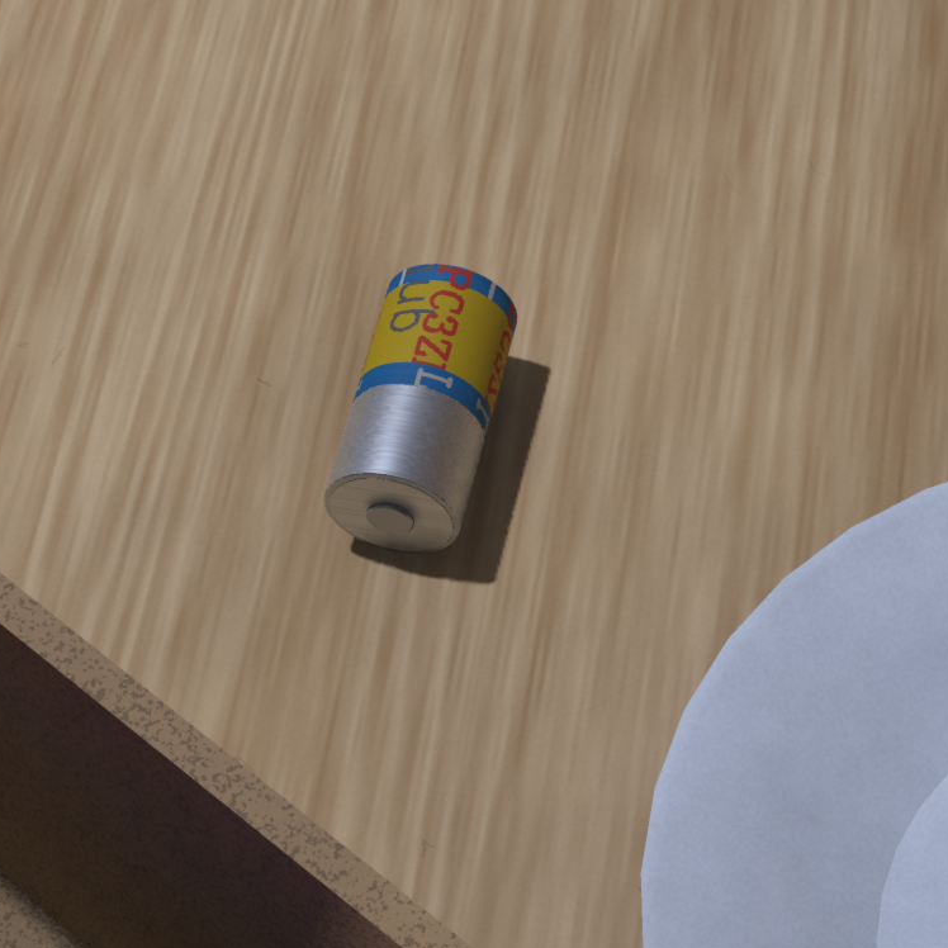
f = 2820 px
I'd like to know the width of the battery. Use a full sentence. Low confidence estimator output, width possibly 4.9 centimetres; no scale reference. The physical width of the battery comes out to 2.5 centimetres.
